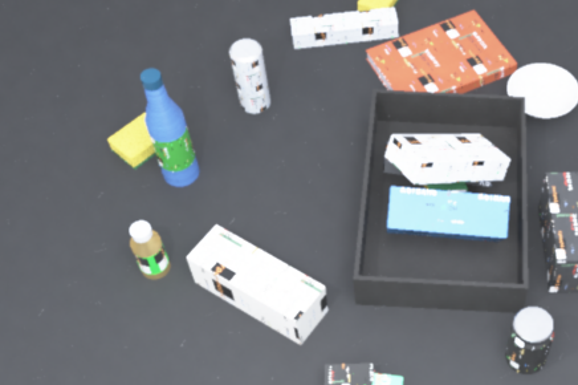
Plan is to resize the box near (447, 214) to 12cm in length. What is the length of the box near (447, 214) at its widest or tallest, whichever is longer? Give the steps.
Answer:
Distance from the camera: about 140.8 cm
Endpoints: (388, 209), (507, 219)
Apparent size = sqrt((507 - 388)^2 + (219 - 209)^2) = 119 px
Focal length: about 930 px
True size = distance from the camera * apparent size / focal length = 140.8 * 119 / 930 = 18.0 cm
